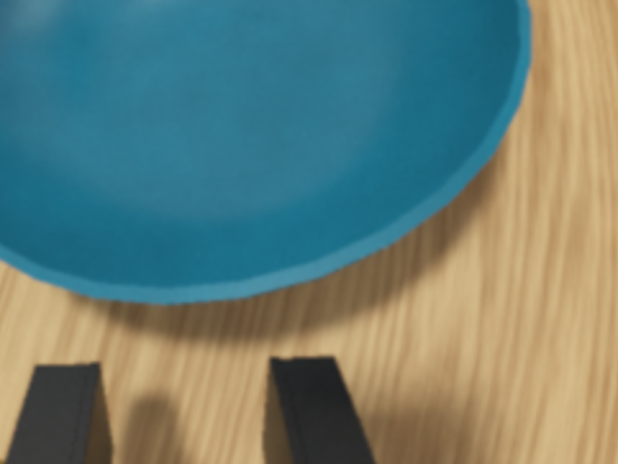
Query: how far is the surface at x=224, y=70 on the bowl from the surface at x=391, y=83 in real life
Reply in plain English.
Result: Measured in 3D, the distance from the surface at x=224, y=70 on the bowl to the surface at x=391, y=83 is 5.3 centimetres.
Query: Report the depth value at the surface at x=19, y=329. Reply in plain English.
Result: The distance from the camera to the surface at x=19, y=329 is 14.4 centimetres.
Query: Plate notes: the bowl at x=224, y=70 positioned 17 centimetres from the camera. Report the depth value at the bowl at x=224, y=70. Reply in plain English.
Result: The bowl at x=224, y=70 sits 17 centimetres from the camera.
